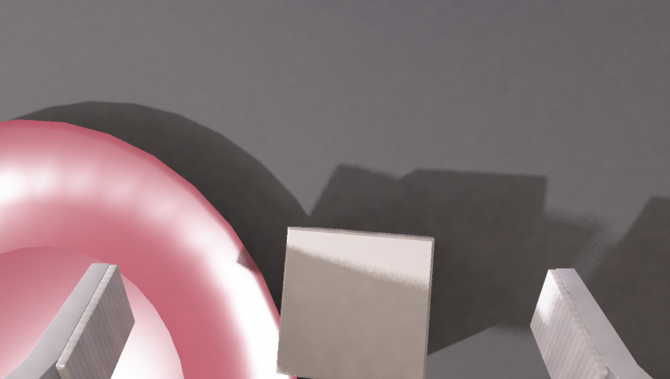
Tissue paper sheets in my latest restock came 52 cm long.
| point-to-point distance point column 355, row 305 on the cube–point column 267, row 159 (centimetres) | 7 |
